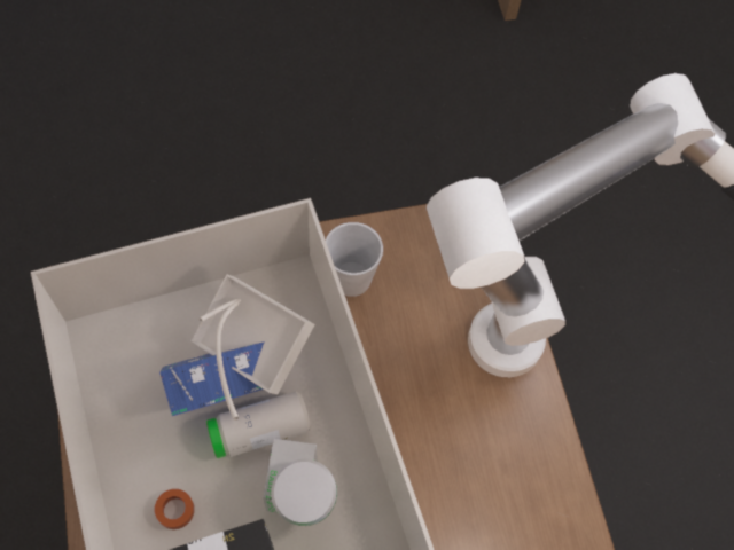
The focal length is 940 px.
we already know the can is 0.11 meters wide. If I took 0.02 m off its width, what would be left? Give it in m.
0.09 m
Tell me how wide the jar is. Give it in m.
0.08 m
